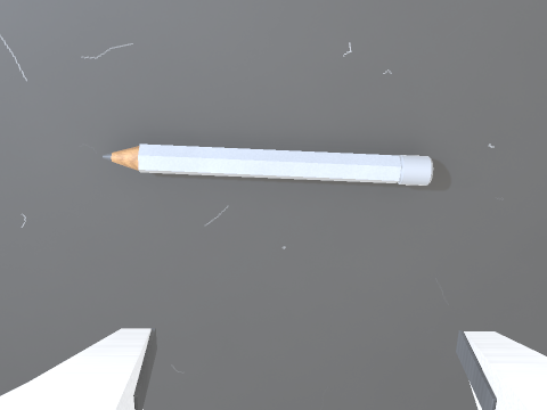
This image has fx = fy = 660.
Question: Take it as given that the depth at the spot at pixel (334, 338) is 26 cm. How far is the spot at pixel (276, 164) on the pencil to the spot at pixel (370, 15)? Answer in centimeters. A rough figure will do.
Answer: Around 6 cm

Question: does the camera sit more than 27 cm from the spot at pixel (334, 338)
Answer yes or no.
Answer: No

